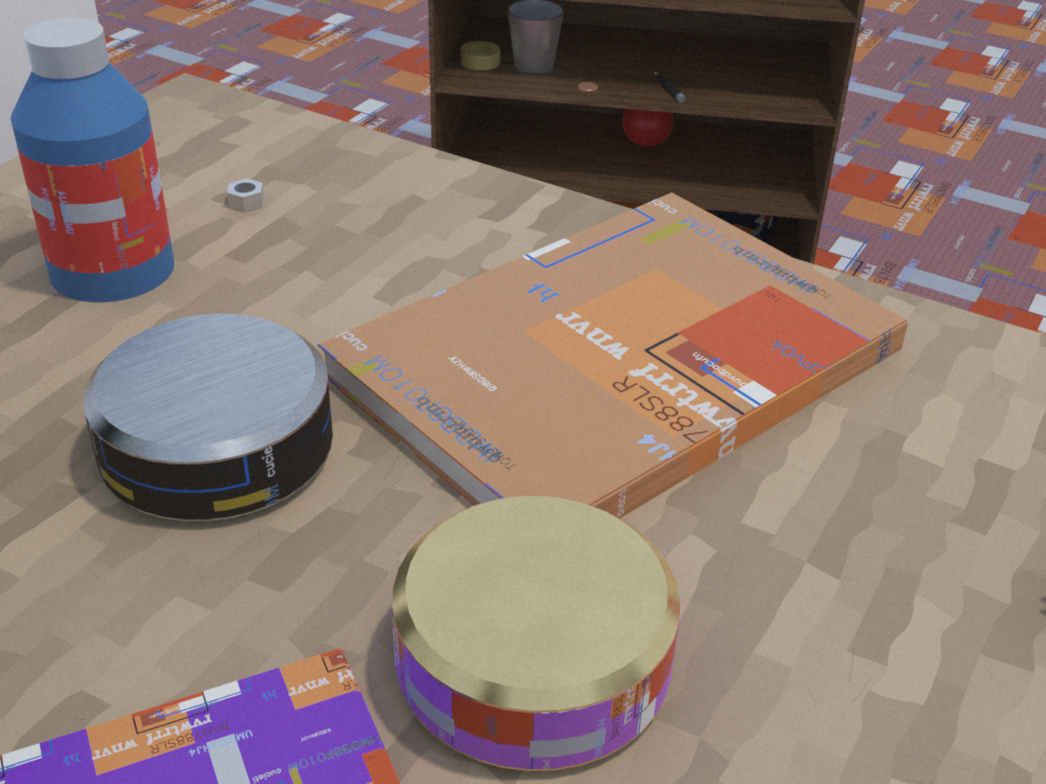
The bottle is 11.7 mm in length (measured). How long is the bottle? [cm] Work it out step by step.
11.7 mm can't be right, so I'll go by the picture.
Distance from the camera ≈ 52.2 cm
Endpoints: (58, 19), (121, 300)
Span in the image = √((121 - 58)² + (300 - 19)²) = 288 px
Focal length ≈ 1260 px
Real span = distance from the camera · span in the image / focal length = 52.2 · 288 / 1260 = 11.9 cm
